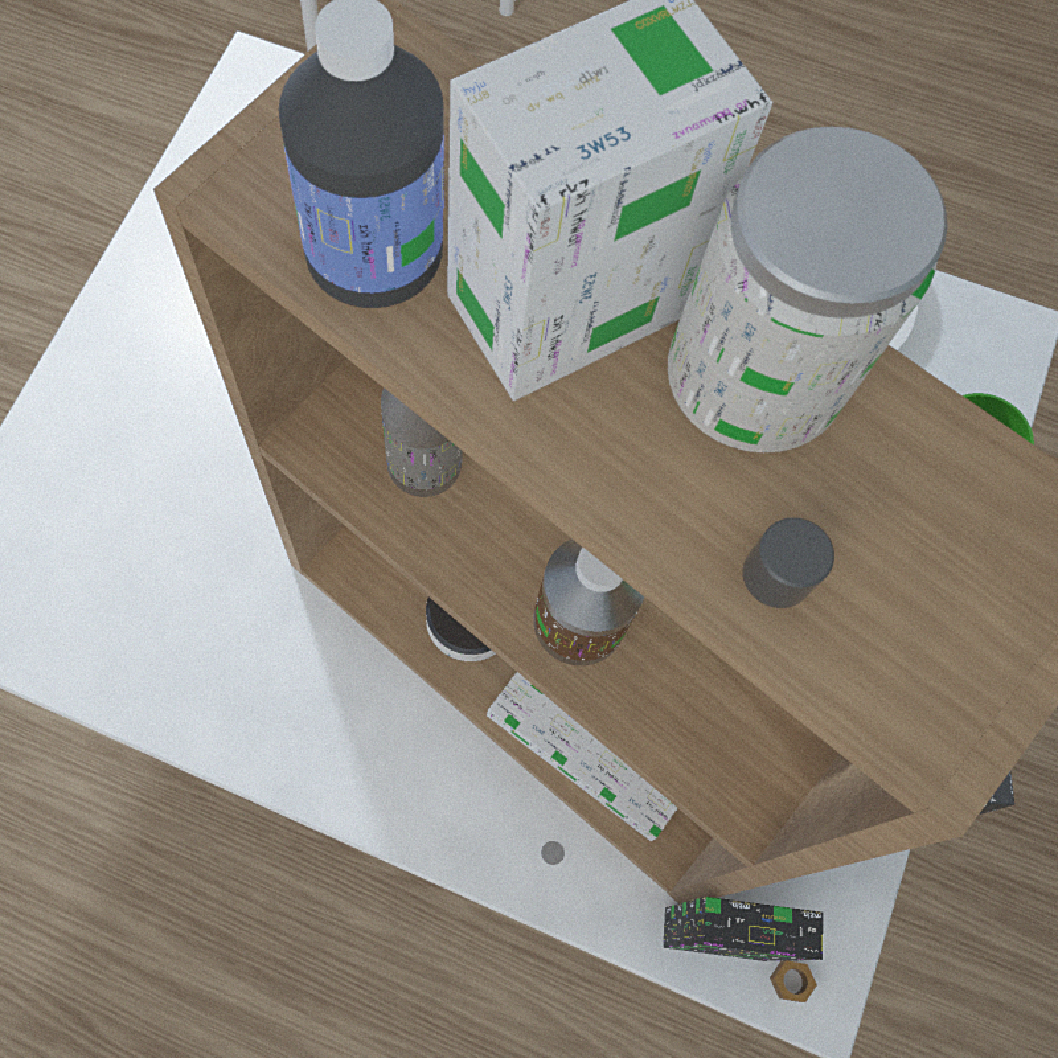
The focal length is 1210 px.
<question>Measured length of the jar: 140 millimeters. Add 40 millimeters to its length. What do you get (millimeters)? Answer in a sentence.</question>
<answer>It works out to 180 millimeters.</answer>
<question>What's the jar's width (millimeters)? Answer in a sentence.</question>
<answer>The width across the jar works out to 77 millimeters.</answer>
